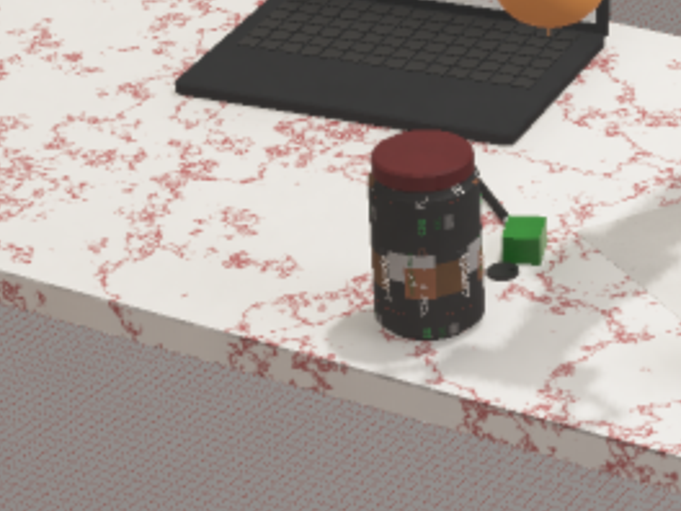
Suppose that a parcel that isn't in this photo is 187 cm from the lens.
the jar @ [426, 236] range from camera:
257 cm.
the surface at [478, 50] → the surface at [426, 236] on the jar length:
47 cm.
